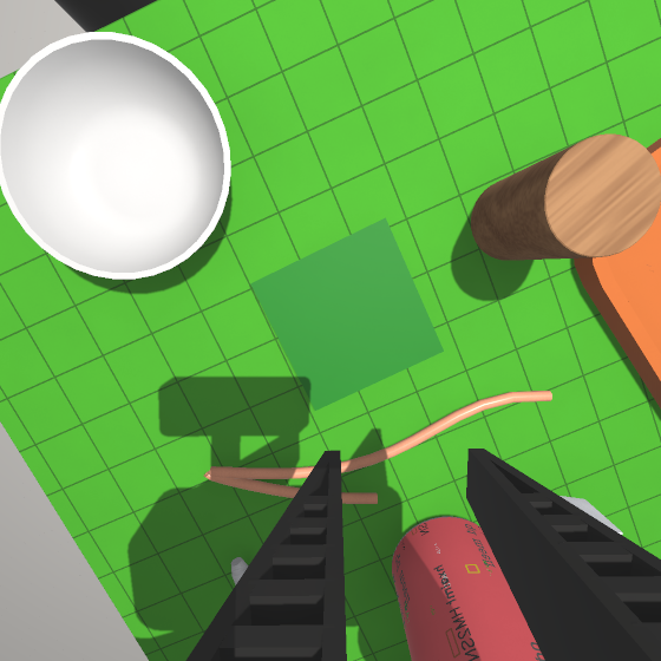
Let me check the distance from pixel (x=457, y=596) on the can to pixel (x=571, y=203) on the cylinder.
The straight-line distance between pixel (x=457, y=596) on the can and pixel (x=571, y=203) on the cylinder is 0.177 m.

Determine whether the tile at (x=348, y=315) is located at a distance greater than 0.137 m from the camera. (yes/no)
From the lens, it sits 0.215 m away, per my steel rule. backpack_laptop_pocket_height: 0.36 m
yes

